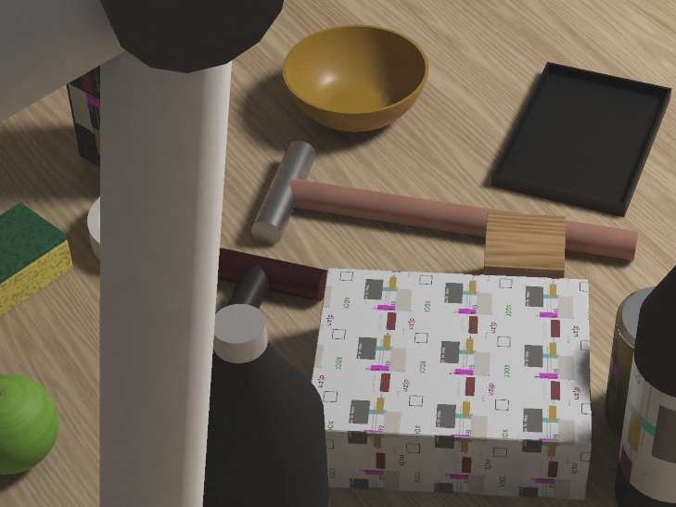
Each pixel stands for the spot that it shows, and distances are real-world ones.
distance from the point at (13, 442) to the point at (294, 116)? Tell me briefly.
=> About 0.471 m apart.
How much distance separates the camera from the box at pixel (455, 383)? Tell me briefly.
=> The camera is 1.16 m from the box at pixel (455, 383).
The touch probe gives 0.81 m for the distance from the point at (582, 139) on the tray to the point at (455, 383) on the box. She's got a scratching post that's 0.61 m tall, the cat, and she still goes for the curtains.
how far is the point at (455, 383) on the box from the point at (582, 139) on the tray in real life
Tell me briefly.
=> It's 0.81 m, as stated.
